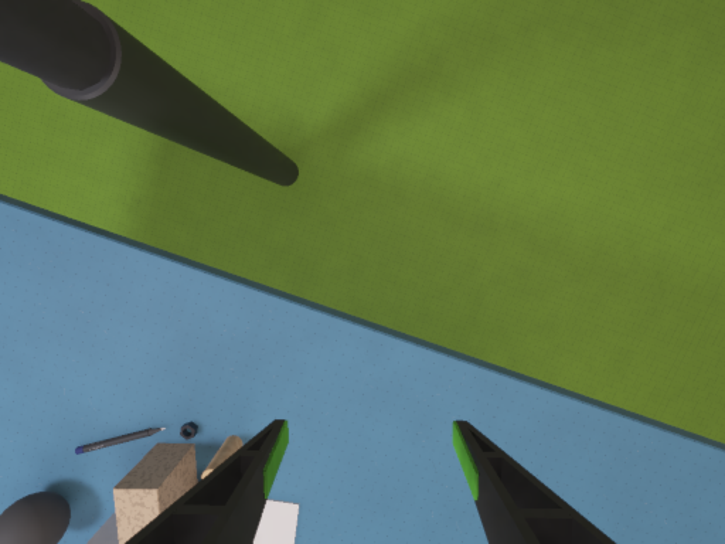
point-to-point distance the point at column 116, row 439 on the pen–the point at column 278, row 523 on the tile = 21 centimeters
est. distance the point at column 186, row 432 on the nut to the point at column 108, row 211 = 109 centimeters
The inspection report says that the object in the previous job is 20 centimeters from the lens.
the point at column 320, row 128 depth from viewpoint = 114 centimeters
